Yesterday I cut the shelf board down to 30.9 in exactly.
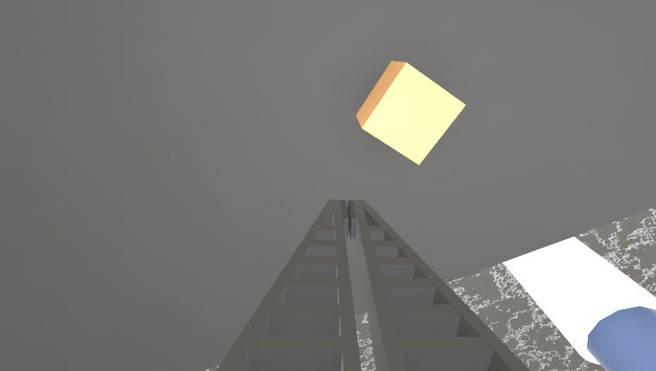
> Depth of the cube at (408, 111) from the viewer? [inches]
The camera is separated from the cube at (408, 111) by 7.8 in.
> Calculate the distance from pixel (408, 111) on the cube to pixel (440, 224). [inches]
Going straight from pixel (408, 111) on the cube to pixel (440, 224) covers 5 in.
